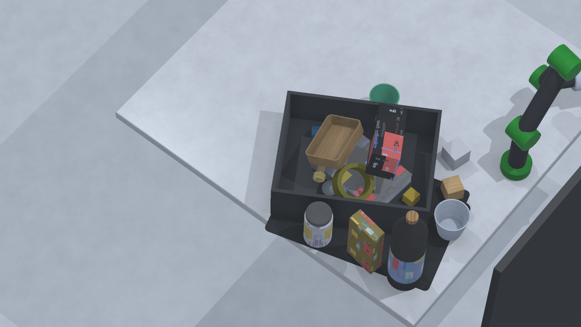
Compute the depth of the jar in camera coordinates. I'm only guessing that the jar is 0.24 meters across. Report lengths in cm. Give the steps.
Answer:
True size ≈ 7.0 cm
Endpoints: (304, 223), (332, 225)
Size in the image = √((332 - 304)² + (225 - 223)²) = 28 px
Focal length ≈ 2050 px
Distance from the camera = focal length · true size / size in the image = 2050 · 7.0 / 28 = 512.5 cm
